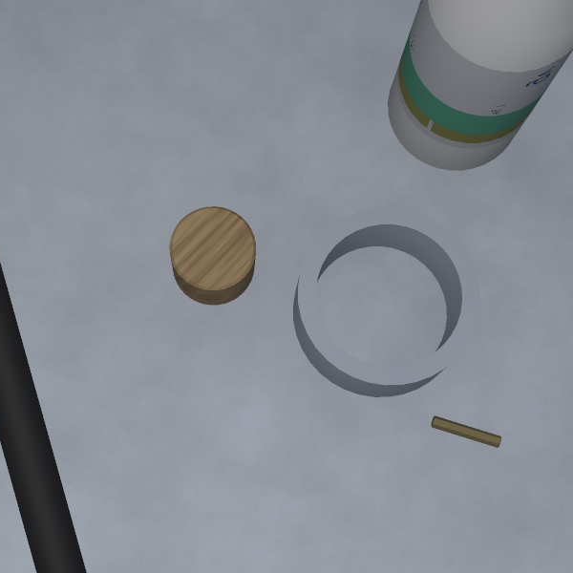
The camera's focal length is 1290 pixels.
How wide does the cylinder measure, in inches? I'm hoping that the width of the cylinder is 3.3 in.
Approx. 1.8 in
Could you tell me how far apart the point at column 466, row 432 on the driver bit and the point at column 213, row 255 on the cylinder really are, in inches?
Approx. 6.6 in
